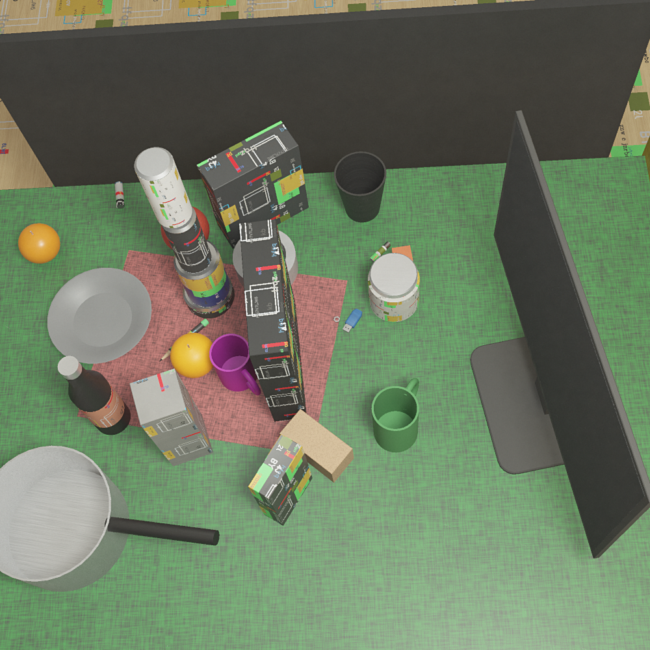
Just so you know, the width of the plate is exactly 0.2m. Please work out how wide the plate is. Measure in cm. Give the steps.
Real size ≈ 20.0 cm (given)
There's nothing to calculate: the width is 20.0 cm.
